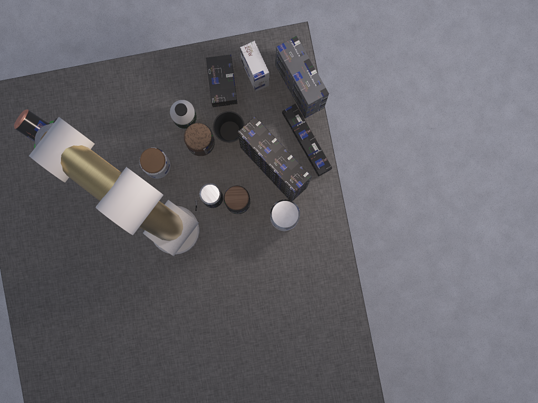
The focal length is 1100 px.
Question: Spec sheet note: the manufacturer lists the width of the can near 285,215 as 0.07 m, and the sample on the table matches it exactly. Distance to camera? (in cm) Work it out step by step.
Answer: Physical size ≈ 7.0 cm (as stated)
Opposite edges: (270, 215), (299, 215)
Apparent size = 299 − 270 = 29 px
Distance = focal length × physical size ÷ apparent size = 1100 × 7.0 ÷ 29 = 265.5 cm
